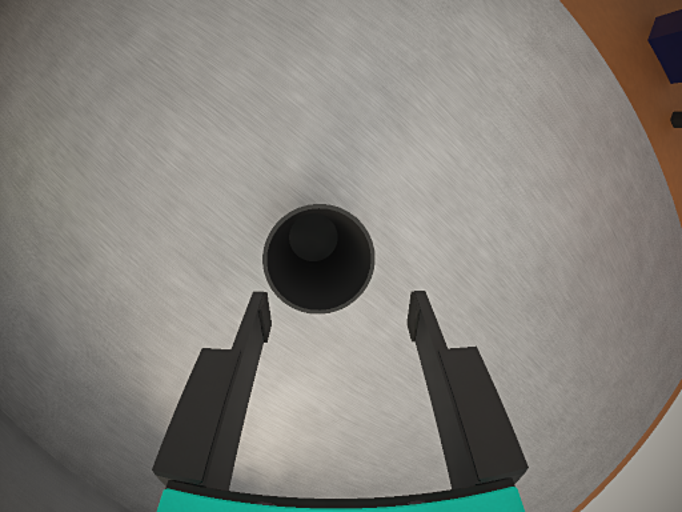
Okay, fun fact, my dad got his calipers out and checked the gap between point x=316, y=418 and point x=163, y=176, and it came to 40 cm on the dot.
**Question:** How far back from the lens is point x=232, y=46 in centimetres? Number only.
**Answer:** 33.2

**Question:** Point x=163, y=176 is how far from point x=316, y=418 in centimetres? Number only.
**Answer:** 40

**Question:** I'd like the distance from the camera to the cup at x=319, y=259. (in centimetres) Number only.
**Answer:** 39.7

